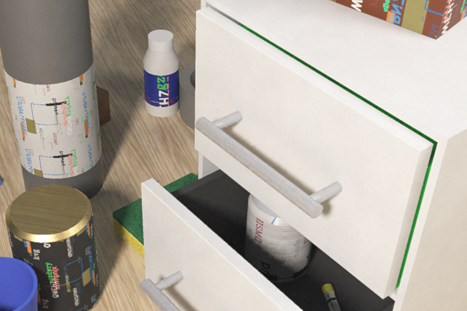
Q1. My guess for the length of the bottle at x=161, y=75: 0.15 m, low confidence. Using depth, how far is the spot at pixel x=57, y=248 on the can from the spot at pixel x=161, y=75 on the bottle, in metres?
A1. 0.342

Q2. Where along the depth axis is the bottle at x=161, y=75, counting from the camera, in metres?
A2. 0.918

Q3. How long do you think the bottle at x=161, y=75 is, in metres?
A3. 0.107

